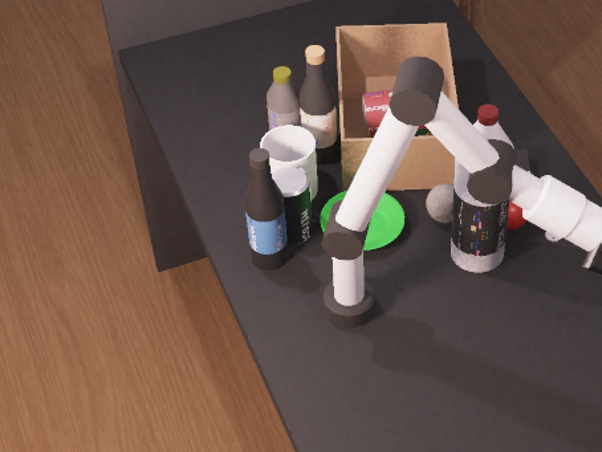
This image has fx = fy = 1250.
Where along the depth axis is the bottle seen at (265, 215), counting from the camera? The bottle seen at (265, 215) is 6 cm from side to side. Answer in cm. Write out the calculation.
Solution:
Real span: about 6.0 cm (given)
Opposite edges: (245, 211), (282, 207)
Span in the image = sqrt((282 - 245)^2 + (211 - 207)^2) = 37 px
Distance from the camera = focal length * real span / span in the image = 1250 * 6.0 / 37 = 202.7 cm
